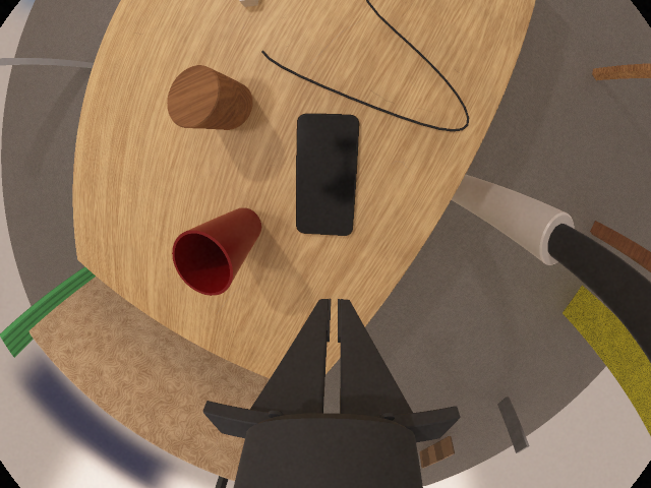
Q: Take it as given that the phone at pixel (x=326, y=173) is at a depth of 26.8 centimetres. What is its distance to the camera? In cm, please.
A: No need to estimate: it's 26.8 centimeters.
